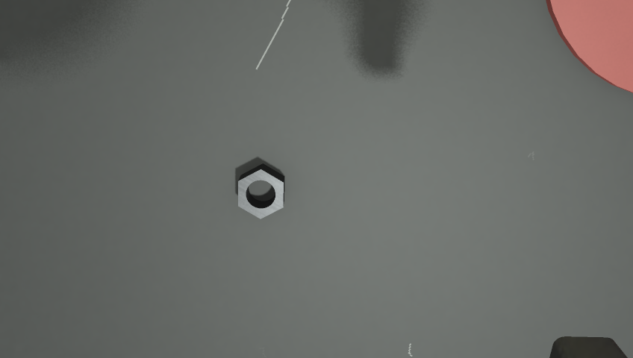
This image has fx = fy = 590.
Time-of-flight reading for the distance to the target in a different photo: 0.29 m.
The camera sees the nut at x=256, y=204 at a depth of 0.21 m.
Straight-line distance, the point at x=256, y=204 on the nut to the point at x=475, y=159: 0.08 m.
